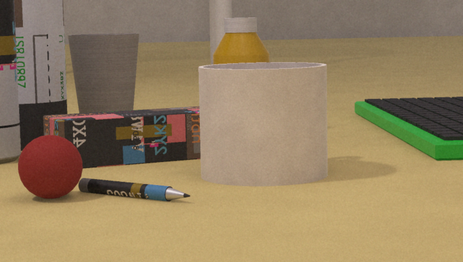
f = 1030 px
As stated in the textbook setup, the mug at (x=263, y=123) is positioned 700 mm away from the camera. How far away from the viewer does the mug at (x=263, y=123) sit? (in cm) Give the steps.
Depth ≈ 70.0 cm (as stated)
There's nothing to calculate: the depth is 70.0 cm.
